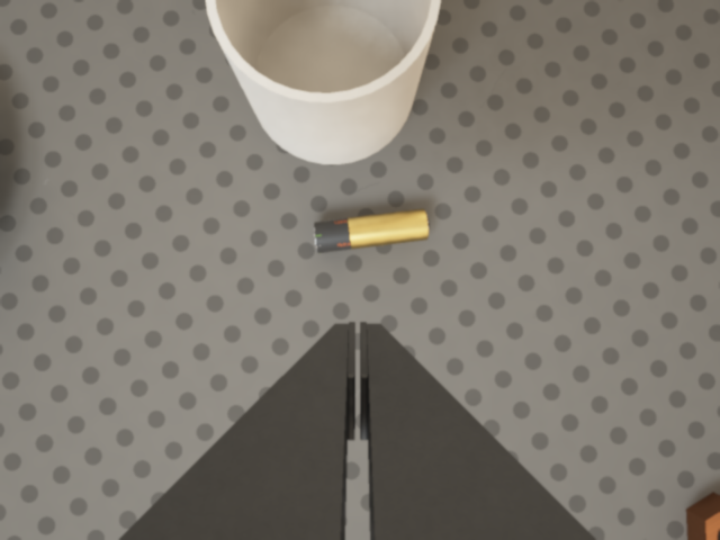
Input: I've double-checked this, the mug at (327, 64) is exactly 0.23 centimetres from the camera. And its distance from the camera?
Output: About 24.4 centimetres, going by the photo. Is 0.23 centimetres a typo?
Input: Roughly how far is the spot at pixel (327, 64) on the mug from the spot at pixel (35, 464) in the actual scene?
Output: 22.4 centimetres
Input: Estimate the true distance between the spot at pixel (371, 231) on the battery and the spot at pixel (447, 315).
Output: 5.3 centimetres
